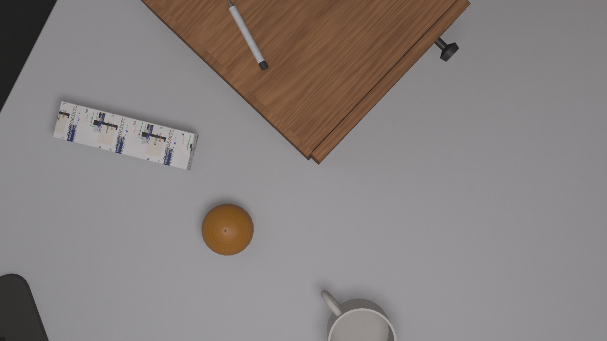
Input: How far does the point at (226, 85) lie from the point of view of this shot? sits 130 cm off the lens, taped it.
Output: That's given as 130 cm.
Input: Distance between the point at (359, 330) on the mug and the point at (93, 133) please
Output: 46.9 cm
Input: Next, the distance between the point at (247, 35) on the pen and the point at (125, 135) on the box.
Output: It comes to 32.4 cm.
